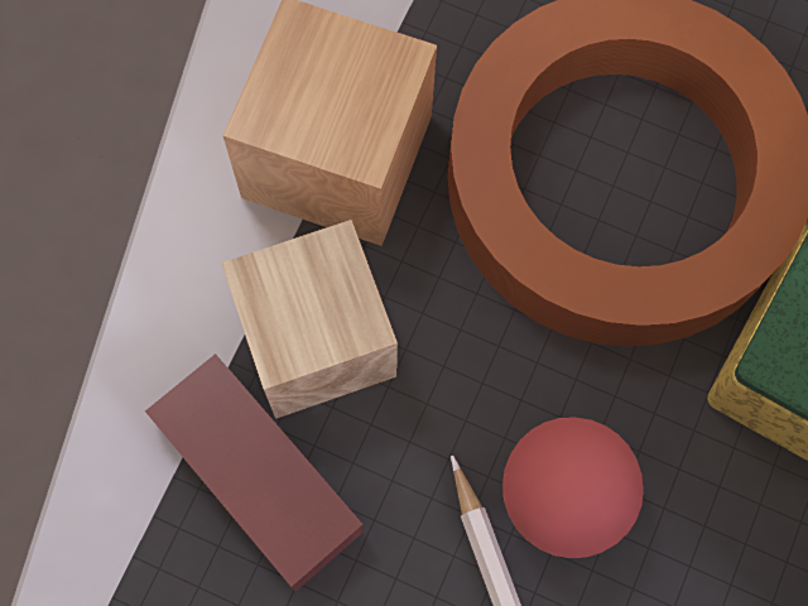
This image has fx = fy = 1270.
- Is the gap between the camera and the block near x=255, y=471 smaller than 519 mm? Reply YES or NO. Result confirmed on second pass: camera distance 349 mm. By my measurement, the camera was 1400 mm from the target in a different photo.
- YES
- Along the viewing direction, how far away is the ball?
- 328 mm
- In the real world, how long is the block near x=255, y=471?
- 65 mm
